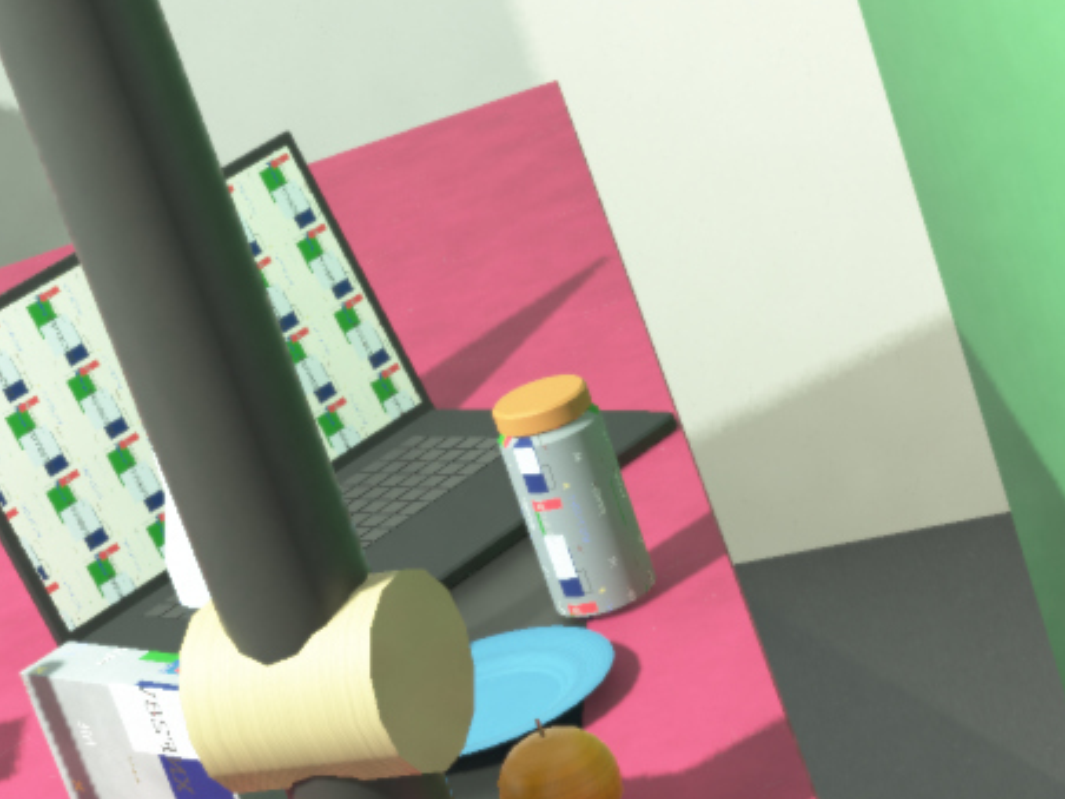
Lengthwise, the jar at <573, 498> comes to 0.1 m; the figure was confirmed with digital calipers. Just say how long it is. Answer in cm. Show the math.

Real size = 10.0 cm, as given
There's nothing to calculate: the length is 10.0 cm.
